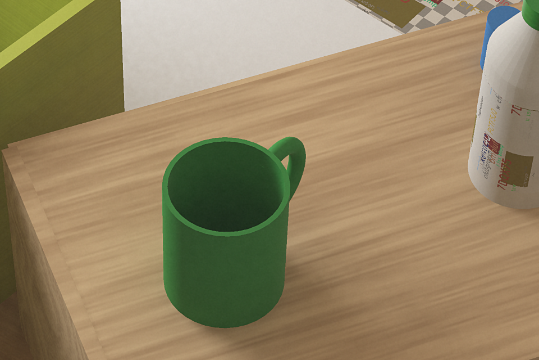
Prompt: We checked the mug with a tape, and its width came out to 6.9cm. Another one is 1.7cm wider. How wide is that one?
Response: That would be 8.6cm.

